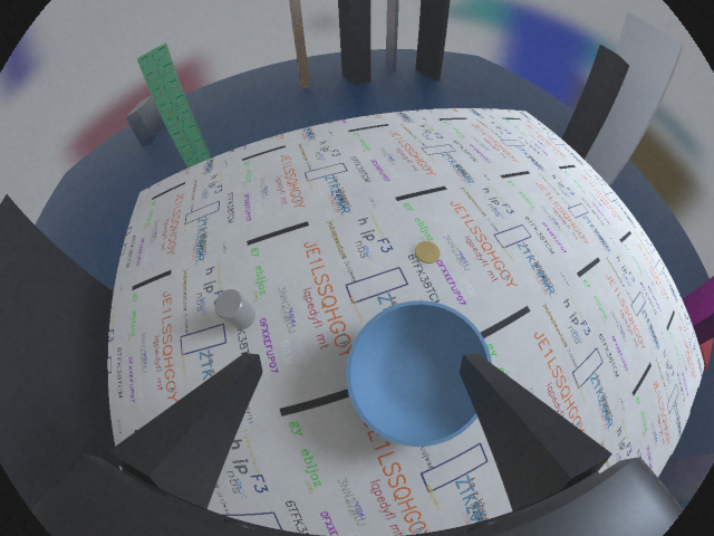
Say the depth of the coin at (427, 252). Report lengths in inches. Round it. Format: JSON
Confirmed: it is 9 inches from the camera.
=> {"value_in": 9}
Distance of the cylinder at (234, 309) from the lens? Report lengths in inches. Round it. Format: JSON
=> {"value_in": 7}
